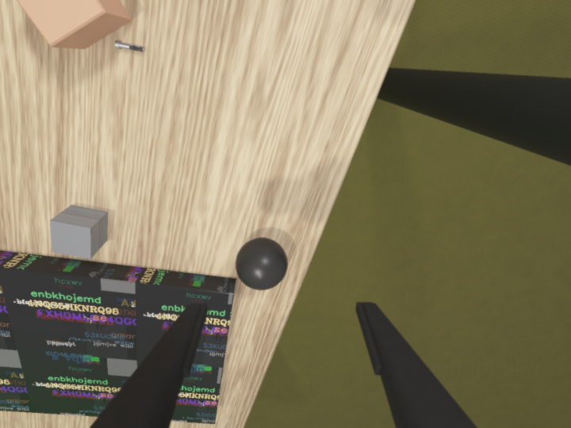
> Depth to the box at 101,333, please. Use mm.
approx. 263mm
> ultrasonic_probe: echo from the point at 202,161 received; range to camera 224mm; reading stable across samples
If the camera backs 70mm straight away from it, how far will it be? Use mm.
294mm
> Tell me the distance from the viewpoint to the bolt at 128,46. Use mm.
approx. 188mm
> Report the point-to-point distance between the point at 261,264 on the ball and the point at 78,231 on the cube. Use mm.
approx. 126mm
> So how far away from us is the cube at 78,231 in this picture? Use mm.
approx. 215mm
